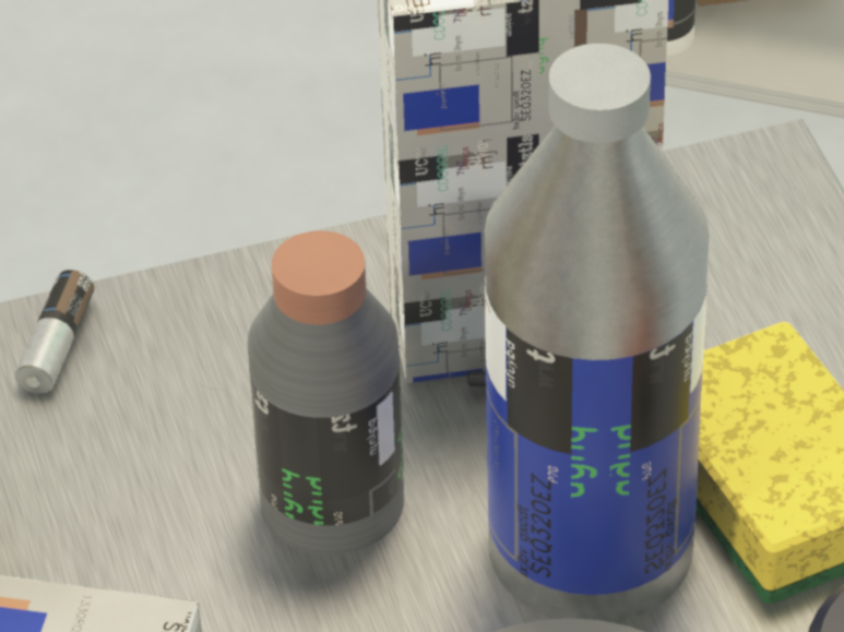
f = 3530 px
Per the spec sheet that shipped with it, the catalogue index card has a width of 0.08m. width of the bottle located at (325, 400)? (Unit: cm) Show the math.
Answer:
Distance ≈ 115.5 cm
Edge pixels: (251, 396), (400, 388)
Apparent span = √((400 - 251)² + (396 - 388)²) = 149 px
True span = distance × apparent span / focal length = 115.5 × 149 / 3530 = 4.9 cm
